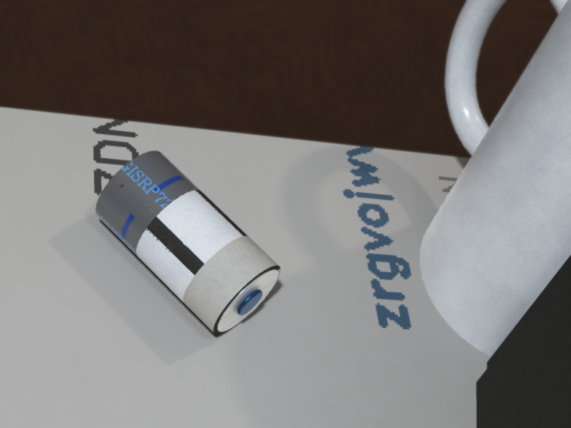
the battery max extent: 0.05 metres.
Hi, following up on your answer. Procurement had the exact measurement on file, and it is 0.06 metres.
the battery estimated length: 0.06 metres.
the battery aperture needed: 0.03 metres.
